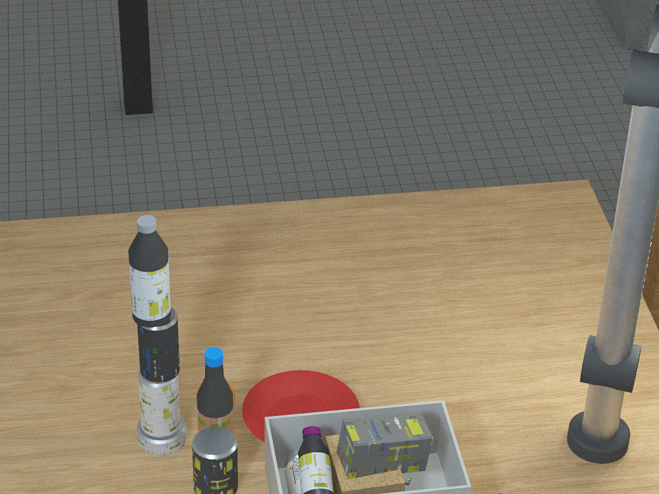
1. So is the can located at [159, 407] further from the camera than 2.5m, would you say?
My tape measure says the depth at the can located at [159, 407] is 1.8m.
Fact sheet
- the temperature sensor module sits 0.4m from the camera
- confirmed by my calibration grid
No
